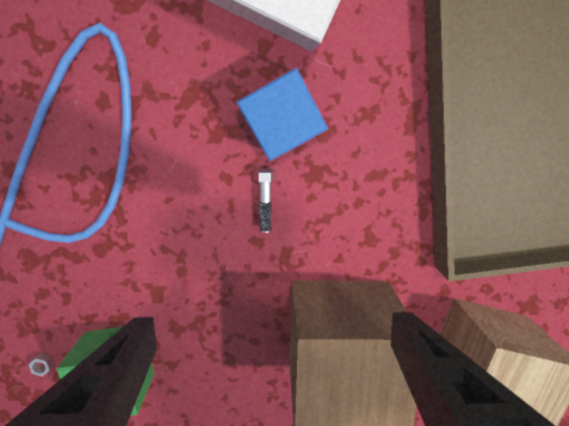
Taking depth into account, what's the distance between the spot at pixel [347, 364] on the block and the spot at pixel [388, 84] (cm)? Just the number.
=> 12.3
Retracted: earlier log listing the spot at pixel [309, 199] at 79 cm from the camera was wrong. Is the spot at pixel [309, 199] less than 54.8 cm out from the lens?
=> yep
